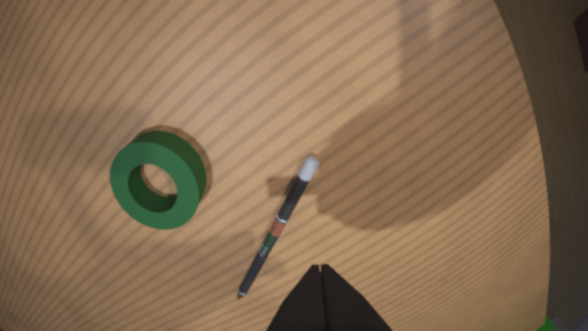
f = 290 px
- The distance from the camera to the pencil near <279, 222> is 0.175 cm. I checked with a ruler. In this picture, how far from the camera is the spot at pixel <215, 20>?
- Roughly 0.131 metres from the viewpoint.
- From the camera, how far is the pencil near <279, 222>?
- That 0.175 cm doesn't fit this picture. I'd estimate 0.175 metres.
